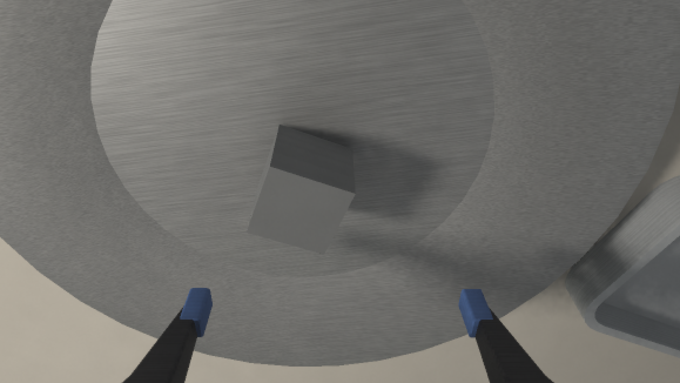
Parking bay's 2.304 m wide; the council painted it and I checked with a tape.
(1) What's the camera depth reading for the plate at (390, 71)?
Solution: Roughly 0.157 m from the viewpoint.
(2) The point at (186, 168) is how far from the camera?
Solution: The point at (186, 168) sits about 0.179 m away.
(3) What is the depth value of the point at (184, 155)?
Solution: The point at (184, 155) sits about 0.176 m away.
